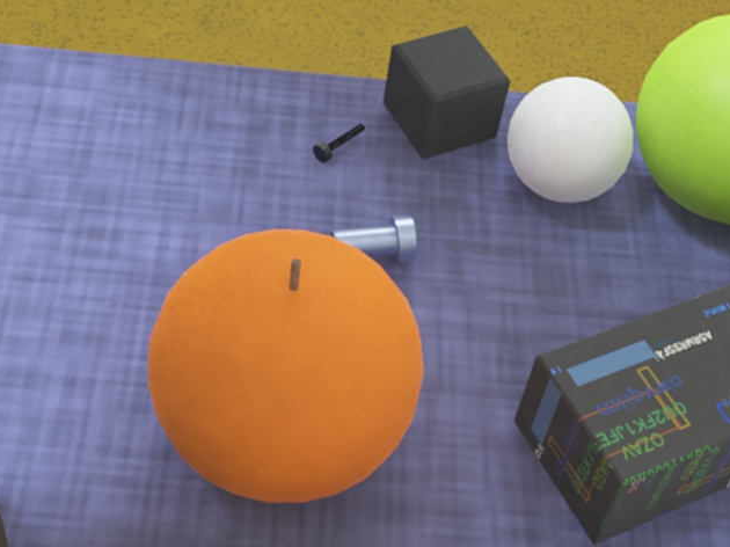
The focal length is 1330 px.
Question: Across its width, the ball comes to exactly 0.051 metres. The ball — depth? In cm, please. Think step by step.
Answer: Actual span ≈ 5.1 cm (as stated)
Endpoints: (508, 140), (632, 140)
Span in the image = 632 - 508 = 124 px
Distance from the camera = focal length · actual span / span in the image = 1330 · 5.1 / 124 = 54.7 cm
